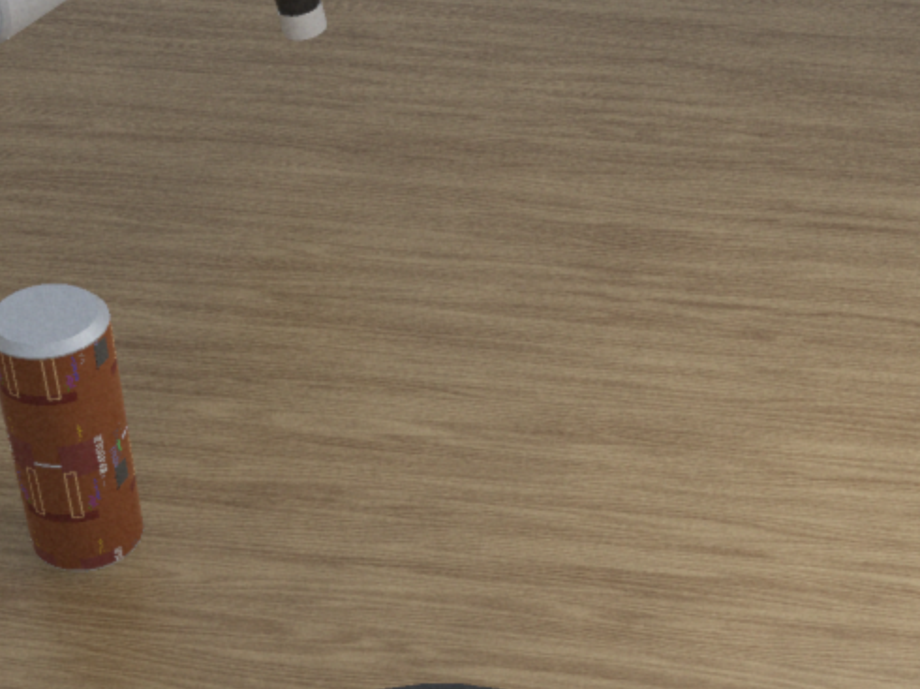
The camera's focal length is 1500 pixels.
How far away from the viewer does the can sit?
about 652 mm
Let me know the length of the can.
about 138 mm
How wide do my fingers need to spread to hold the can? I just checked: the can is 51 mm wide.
51 mm
